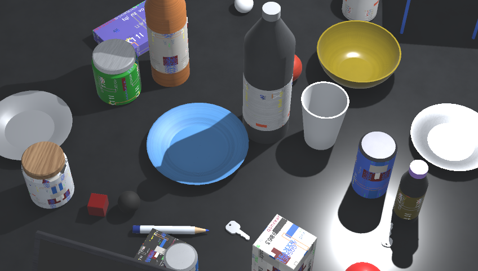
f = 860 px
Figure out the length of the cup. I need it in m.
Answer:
0.13 meters
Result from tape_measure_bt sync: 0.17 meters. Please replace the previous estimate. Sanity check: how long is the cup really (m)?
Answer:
0.17 meters
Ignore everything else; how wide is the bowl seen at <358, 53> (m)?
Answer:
0.22 meters
